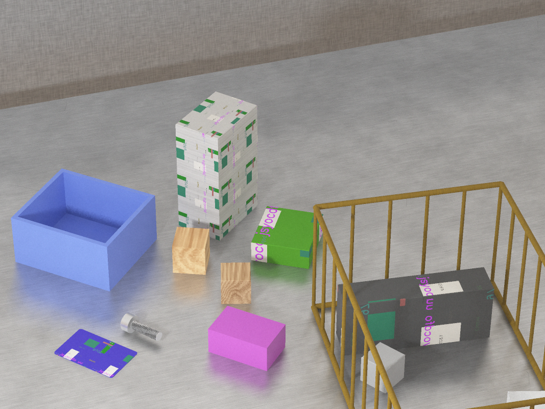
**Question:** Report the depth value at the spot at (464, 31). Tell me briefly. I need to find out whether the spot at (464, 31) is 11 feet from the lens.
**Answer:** The camera is 9 feet from the spot at (464, 31).

